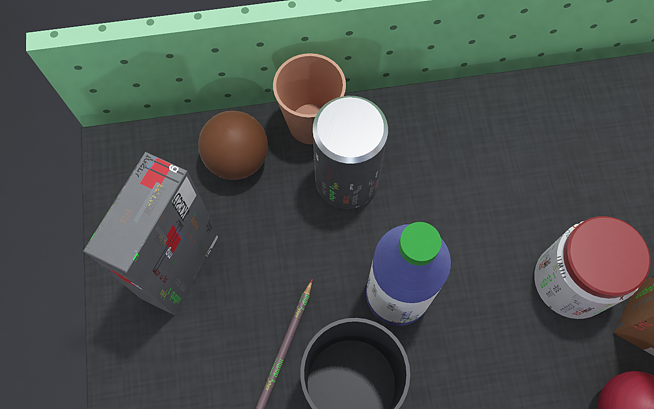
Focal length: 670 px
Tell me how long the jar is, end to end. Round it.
11cm
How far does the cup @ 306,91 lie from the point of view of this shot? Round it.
70cm
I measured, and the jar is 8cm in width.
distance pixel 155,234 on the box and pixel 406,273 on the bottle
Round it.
21cm
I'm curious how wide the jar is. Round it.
8cm
